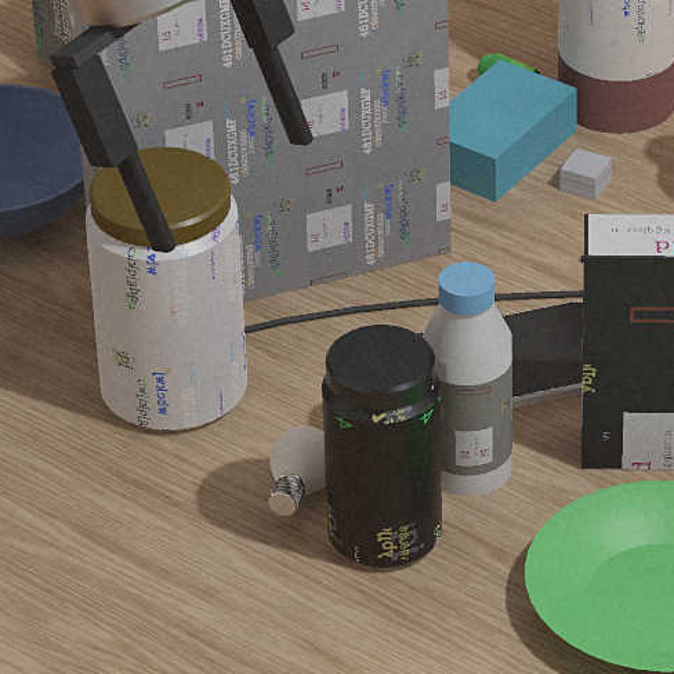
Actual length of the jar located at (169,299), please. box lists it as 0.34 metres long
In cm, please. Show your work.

Actual size ≈ 34.0 cm (given)
Answer: 34.0 cm
